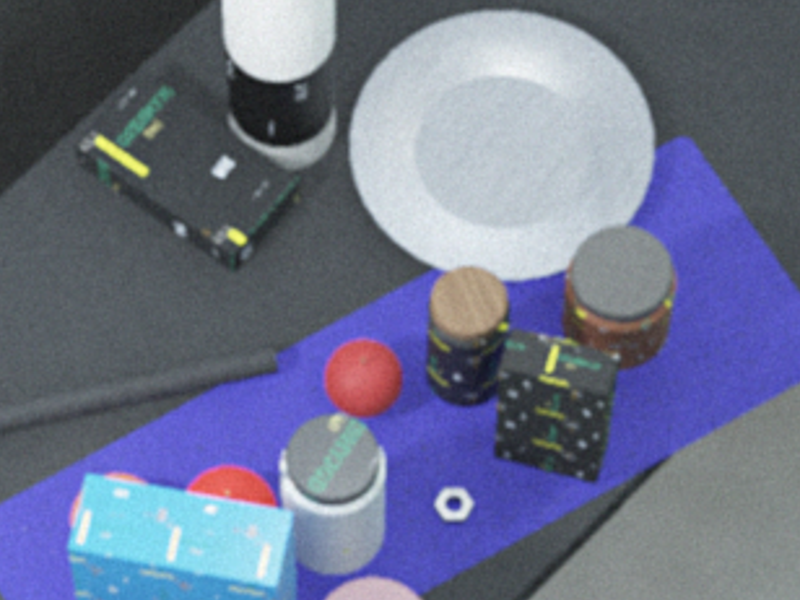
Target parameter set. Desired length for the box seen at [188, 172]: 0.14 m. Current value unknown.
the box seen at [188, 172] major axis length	0.17 m
